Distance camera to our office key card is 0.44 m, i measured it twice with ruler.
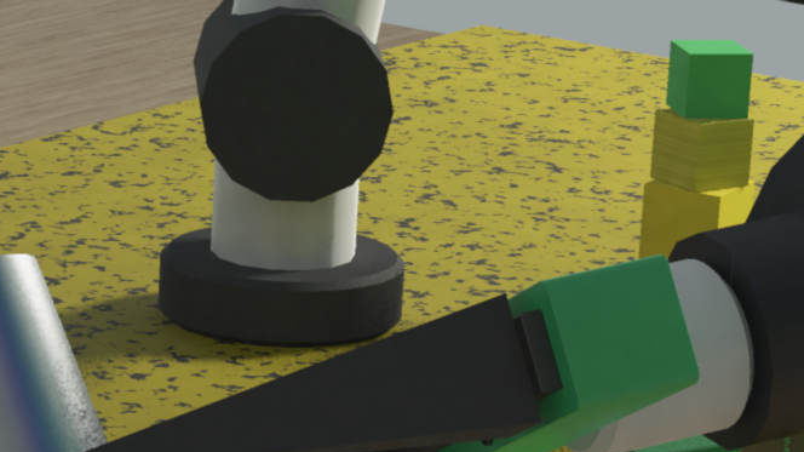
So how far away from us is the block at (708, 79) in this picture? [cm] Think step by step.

Real size ≈ 4.5 cm
Edge pixels: (667, 79), (751, 79)
Size in the image = 751 - 667 = 84 px
Focal length ≈ 4140 px
Depth = focal length · real size / size in the image = 4140 · 4.5 / 84 = 221.8 cm
